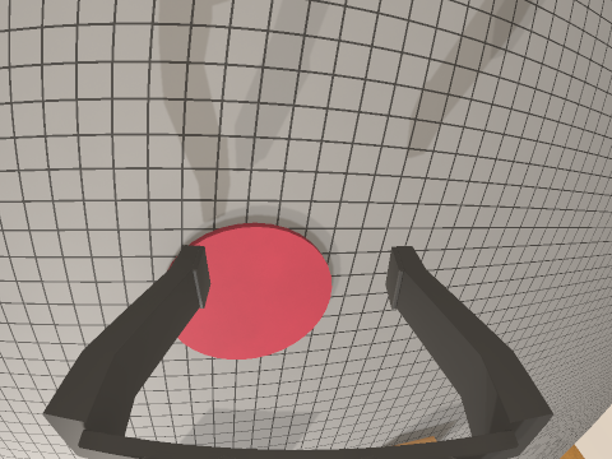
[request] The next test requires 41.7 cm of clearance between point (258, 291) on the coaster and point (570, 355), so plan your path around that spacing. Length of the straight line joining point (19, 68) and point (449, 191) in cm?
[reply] 21.8 cm.
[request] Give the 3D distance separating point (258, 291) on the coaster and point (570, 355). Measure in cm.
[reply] 41.8 cm.
